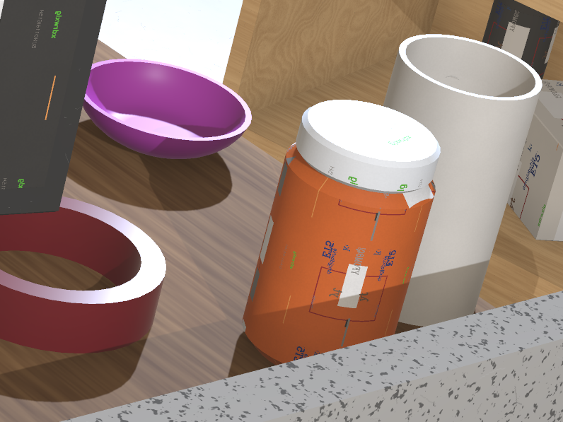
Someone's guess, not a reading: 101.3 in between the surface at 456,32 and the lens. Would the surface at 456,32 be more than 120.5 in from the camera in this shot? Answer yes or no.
No.
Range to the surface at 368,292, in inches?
49.9
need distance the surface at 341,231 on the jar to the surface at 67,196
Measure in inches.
7.3
